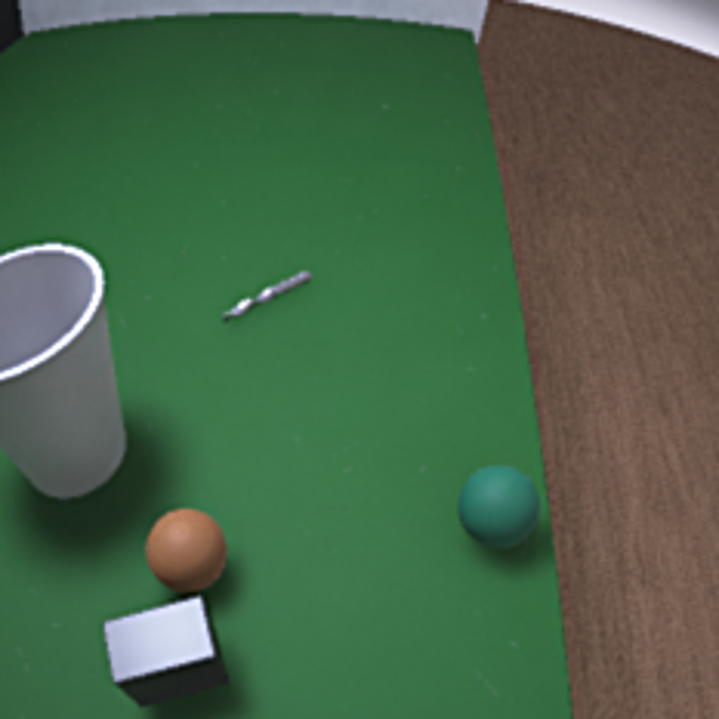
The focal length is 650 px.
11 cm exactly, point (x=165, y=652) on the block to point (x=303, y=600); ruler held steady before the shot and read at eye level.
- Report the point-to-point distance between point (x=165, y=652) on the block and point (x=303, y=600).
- 11 cm.
